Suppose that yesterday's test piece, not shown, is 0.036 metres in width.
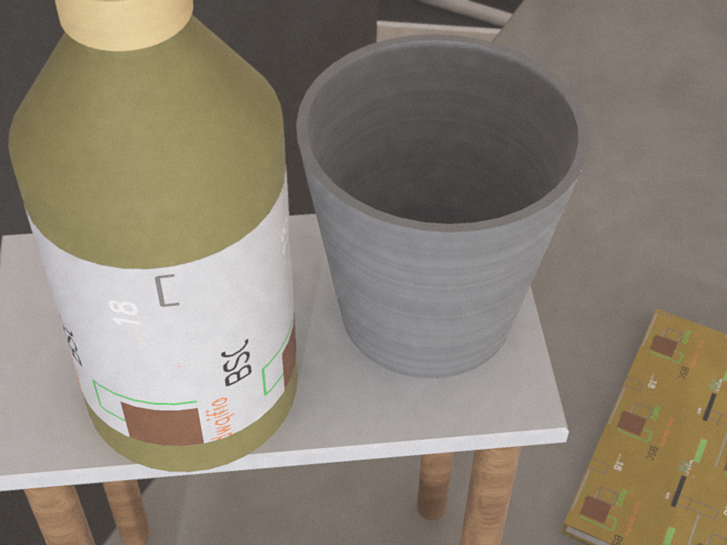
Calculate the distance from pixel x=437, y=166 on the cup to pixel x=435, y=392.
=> 0.075 metres
